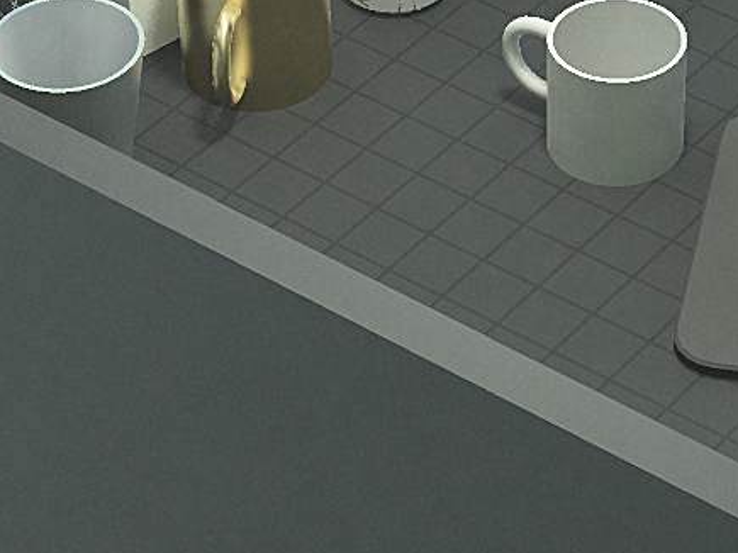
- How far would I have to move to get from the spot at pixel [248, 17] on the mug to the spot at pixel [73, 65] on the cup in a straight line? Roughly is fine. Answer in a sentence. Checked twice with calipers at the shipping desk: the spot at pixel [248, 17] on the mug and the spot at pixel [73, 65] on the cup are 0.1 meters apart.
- Between the spot at pixel [248, 17] on the mug and the spot at pixel [73, 65] on the cup, the distance is 0.1 meters.
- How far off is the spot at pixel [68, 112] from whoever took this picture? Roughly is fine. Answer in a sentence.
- The camera sees the spot at pixel [68, 112] at a depth of 1.9 meters.
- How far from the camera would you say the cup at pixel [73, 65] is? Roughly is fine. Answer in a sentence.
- The cup at pixel [73, 65] is at a depth of 2 meters.
